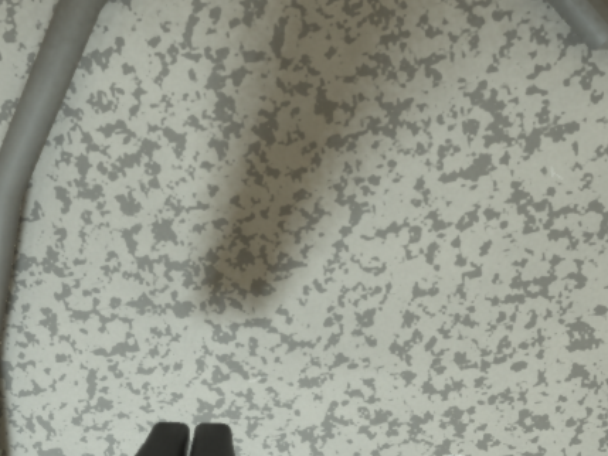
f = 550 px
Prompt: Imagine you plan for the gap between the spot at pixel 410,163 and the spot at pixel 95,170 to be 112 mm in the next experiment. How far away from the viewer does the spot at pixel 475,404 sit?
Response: 115 mm

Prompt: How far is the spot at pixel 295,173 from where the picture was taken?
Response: 104 mm

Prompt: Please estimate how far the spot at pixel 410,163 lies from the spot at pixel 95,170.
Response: 59 mm

